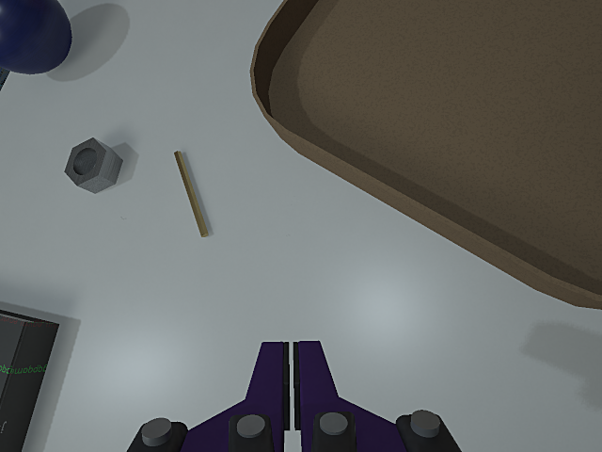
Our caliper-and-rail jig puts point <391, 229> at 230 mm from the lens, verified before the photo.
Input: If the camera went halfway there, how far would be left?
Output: It works out to 115 mm.
